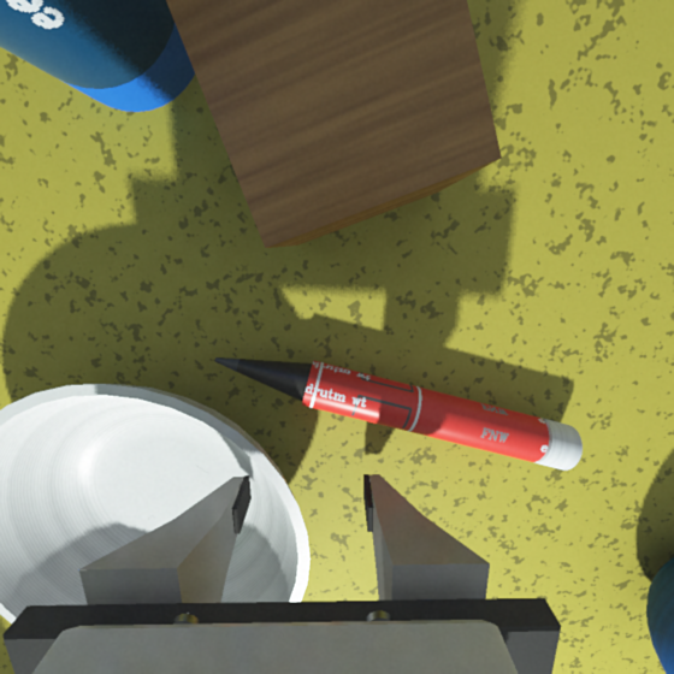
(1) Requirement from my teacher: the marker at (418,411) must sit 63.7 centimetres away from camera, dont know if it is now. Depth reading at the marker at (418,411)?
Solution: 10.1 centimetres.
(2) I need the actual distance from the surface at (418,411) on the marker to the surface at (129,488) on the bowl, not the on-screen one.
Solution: 10.3 centimetres.
